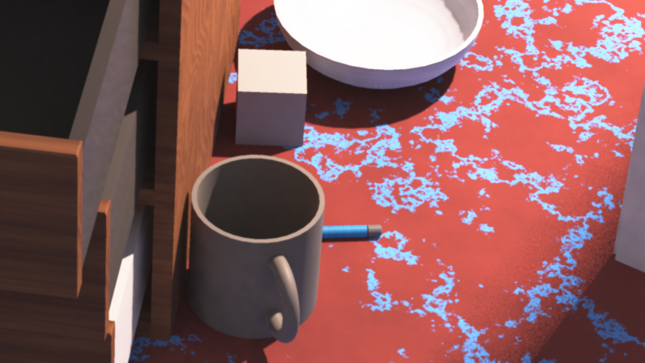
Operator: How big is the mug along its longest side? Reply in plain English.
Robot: It's 0.11 metres long.
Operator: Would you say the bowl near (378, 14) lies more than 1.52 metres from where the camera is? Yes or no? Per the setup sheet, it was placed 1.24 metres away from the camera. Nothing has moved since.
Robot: no
